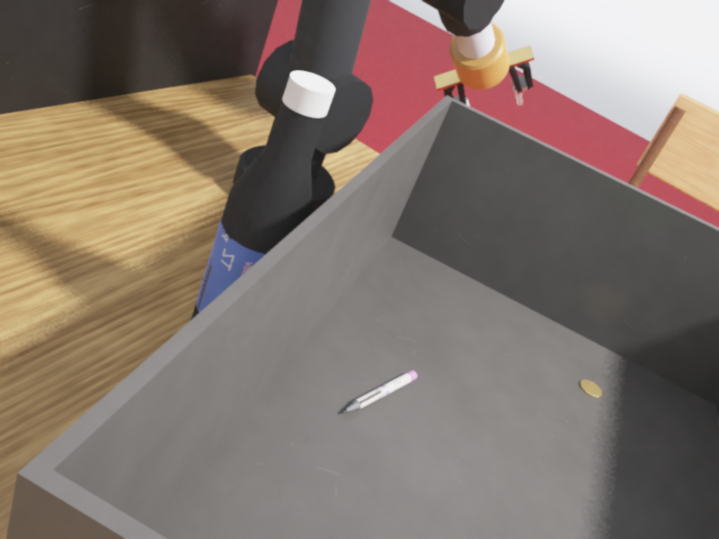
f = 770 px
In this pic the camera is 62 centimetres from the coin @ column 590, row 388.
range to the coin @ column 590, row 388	62 centimetres
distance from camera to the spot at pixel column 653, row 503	53 centimetres
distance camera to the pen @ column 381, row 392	52 centimetres
